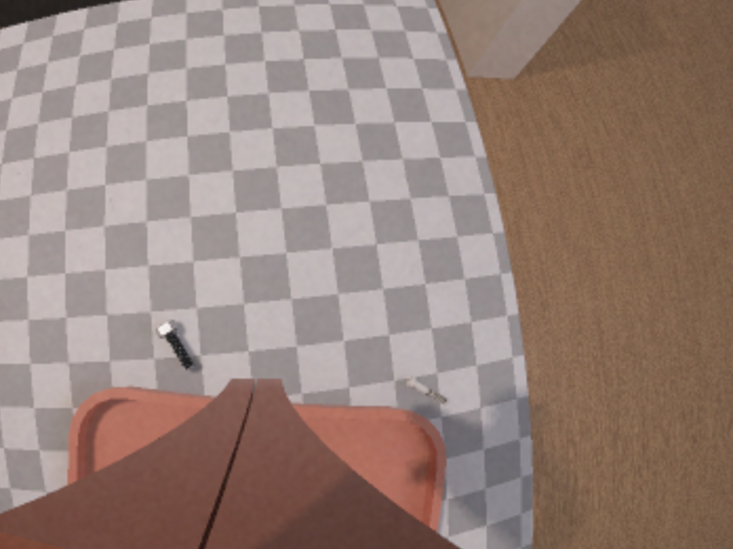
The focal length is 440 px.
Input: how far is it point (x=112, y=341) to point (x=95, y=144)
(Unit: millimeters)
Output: 176 millimetres.
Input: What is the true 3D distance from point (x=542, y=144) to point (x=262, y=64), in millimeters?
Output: 1417 millimetres.
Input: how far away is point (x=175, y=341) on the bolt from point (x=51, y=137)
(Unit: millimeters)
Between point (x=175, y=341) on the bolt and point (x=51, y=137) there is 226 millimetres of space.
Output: 226 millimetres.
